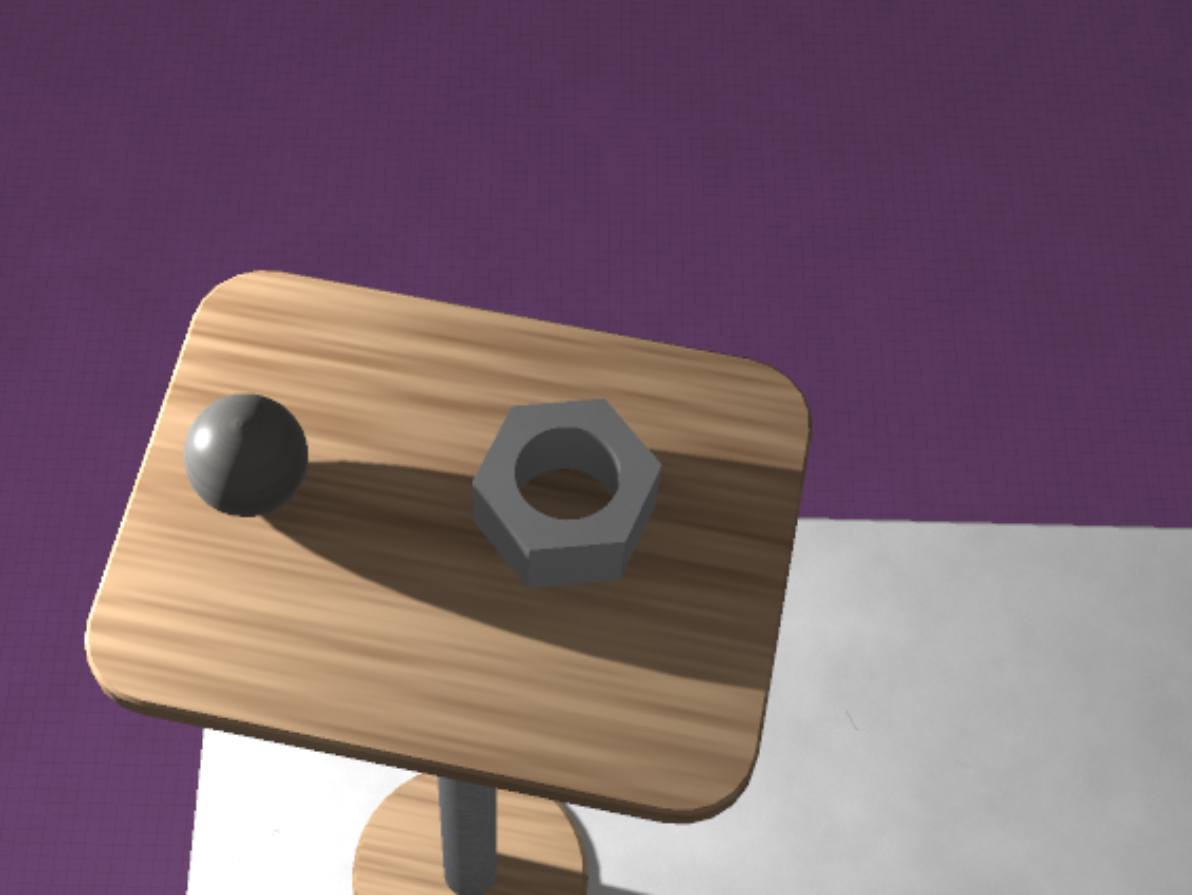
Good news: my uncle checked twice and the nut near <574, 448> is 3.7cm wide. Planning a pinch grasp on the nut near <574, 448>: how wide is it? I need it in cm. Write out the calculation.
Physical span = 3.7 cm (as stated)
There's nothing to calculate: the width is 3.7 cm.
